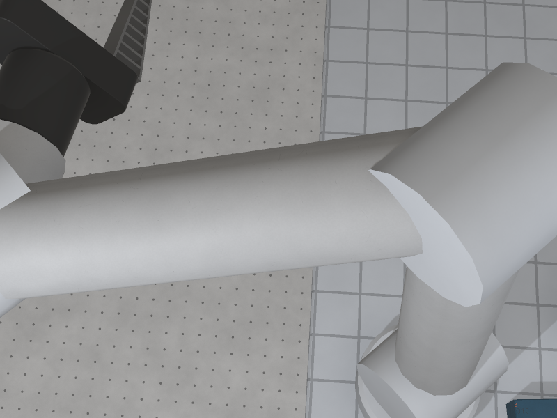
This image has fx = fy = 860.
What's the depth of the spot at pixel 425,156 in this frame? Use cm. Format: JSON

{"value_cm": 39.7}

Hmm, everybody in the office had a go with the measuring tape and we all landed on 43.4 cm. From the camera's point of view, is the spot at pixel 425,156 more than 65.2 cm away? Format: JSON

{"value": false}

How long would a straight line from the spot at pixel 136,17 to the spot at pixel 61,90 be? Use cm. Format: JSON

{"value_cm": 12.7}

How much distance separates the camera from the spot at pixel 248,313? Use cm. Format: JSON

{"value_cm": 160}

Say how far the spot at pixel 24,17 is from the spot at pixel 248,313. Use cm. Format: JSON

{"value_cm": 107.9}

